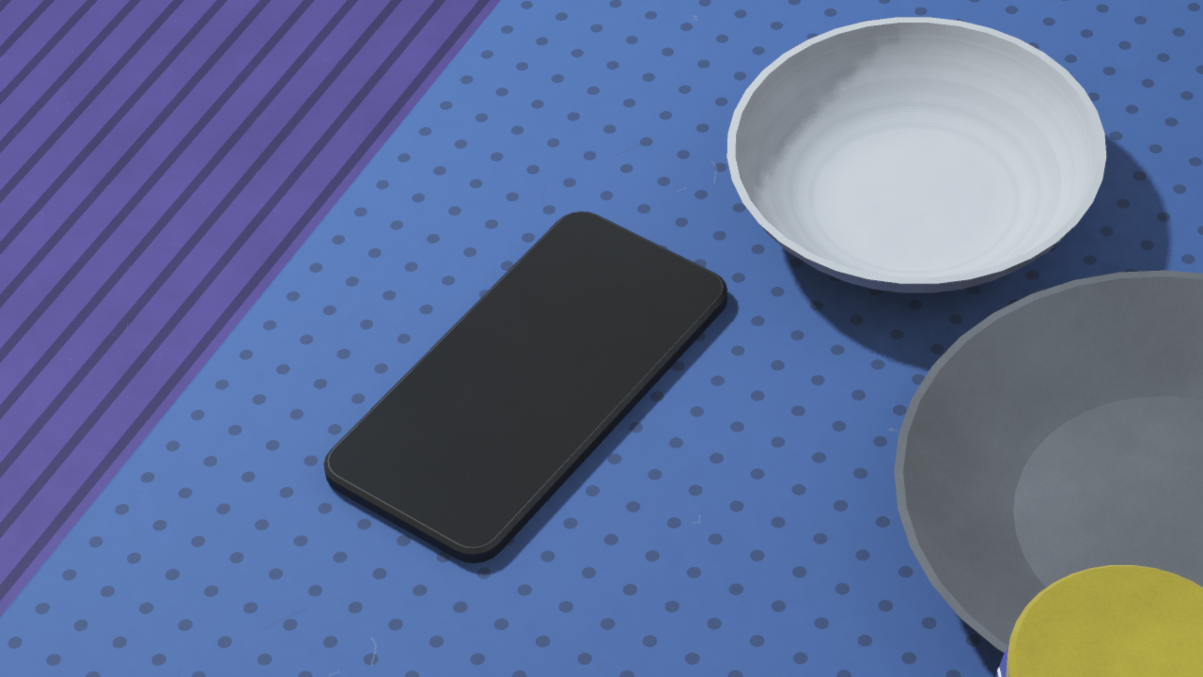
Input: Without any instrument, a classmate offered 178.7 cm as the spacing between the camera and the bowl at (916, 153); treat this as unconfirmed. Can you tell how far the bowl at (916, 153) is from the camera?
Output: ~117.4 cm.
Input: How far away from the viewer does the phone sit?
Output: ~110.2 cm.
